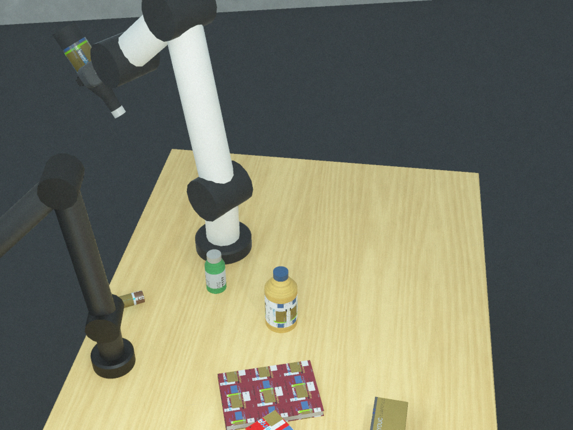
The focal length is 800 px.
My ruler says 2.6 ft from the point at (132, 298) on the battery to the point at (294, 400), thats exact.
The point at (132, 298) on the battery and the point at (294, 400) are 2.6 ft apart.
